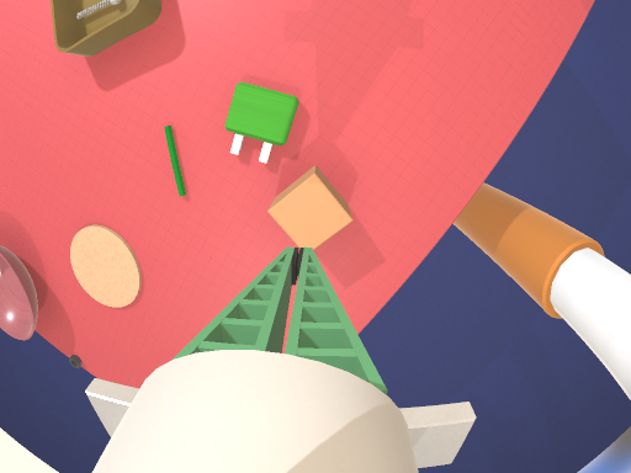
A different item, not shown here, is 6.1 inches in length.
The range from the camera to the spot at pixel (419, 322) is 52.2 inches.
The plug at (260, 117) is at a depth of 8.4 inches.
